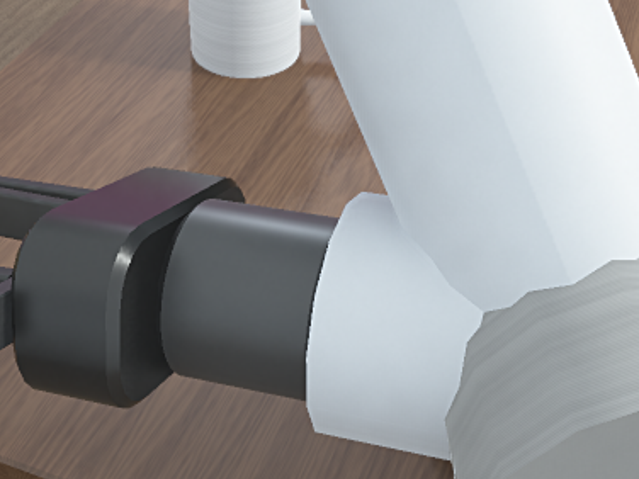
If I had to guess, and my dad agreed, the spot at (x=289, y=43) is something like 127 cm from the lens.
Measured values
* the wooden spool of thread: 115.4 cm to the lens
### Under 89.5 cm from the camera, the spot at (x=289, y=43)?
yes

